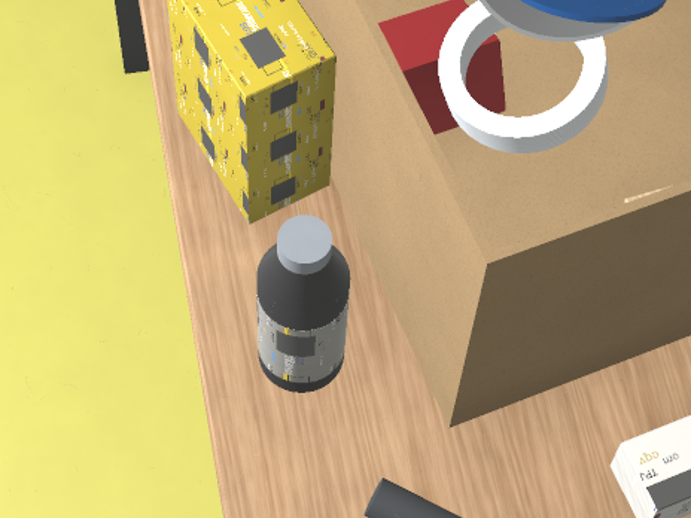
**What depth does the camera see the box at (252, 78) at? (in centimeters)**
Depth: 99.7 cm.

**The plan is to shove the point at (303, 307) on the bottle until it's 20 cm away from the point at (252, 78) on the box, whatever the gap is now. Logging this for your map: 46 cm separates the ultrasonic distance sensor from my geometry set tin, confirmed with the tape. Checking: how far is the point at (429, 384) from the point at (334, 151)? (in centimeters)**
The distance is about 16.1 cm.

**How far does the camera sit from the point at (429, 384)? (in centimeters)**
Depth: 107.7 cm.

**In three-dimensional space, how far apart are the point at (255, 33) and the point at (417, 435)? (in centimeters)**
Roughly 26.1 cm in a straight line.

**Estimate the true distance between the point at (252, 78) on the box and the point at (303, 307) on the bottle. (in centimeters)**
About 13.5 cm apart.

